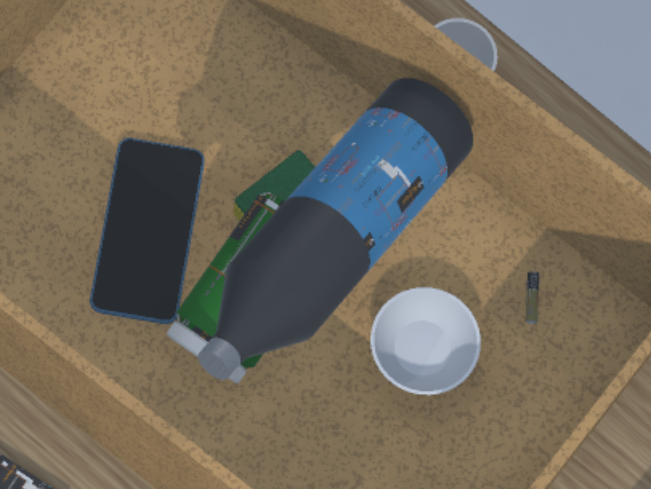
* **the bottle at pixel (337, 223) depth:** 8.4 ft
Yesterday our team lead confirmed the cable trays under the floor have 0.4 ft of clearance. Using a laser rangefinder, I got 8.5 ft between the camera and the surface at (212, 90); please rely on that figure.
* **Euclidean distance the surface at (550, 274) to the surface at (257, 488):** 1 ft
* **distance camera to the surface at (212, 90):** 8.5 ft
